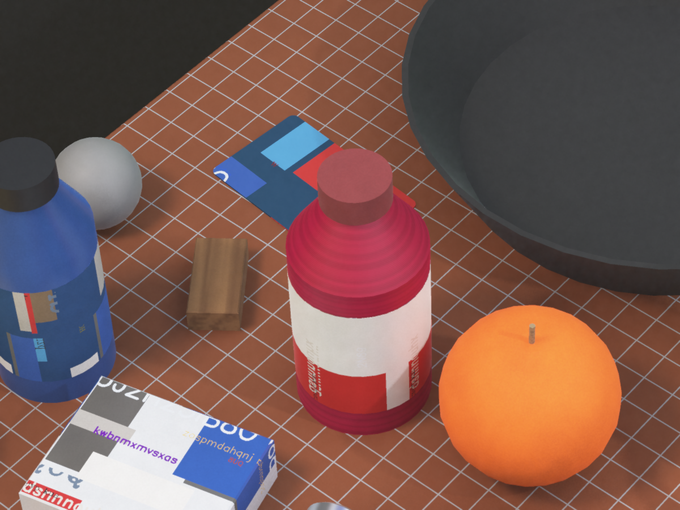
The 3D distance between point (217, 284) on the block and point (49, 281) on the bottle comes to 10.5 cm.
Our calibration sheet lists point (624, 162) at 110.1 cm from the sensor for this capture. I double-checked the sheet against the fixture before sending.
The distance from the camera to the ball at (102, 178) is 106 cm.
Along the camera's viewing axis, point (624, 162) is 110.1 cm out.
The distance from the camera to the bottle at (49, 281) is 96.5 cm.
